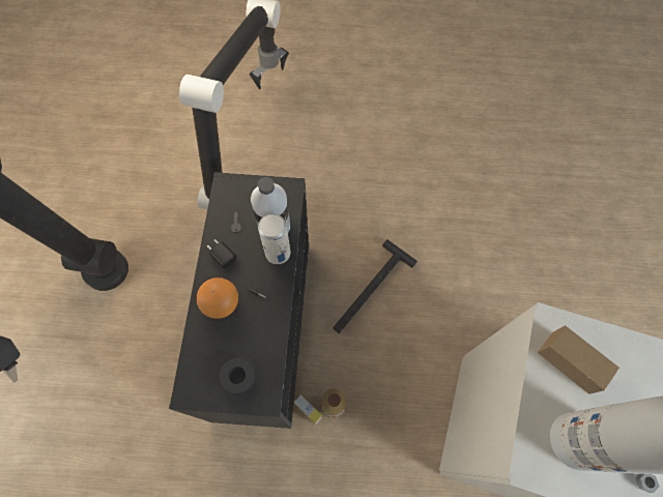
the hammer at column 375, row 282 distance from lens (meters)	1.389
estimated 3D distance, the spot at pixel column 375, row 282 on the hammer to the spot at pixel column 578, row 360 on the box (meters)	0.665
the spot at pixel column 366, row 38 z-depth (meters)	1.79
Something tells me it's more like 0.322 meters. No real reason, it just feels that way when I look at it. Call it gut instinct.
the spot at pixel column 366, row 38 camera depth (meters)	1.79
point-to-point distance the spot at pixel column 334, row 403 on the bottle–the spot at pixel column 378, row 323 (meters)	0.294
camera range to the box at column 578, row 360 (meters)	0.791
